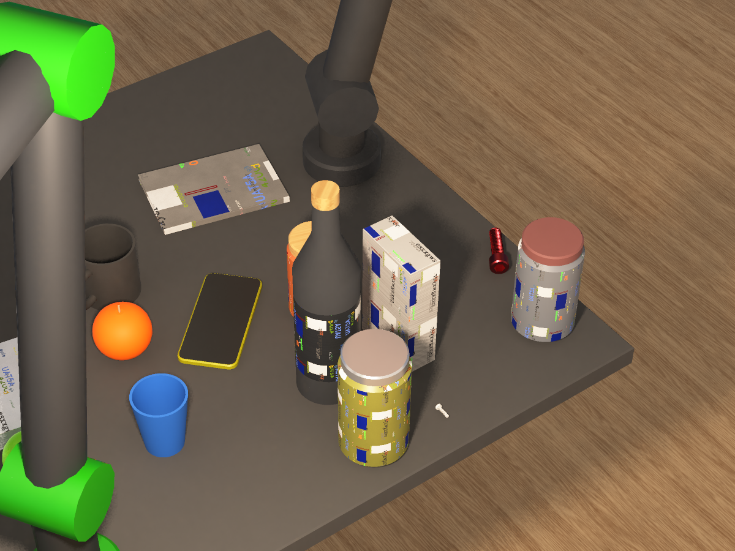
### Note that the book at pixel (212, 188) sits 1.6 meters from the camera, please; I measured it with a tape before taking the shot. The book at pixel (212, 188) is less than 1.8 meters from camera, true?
yep

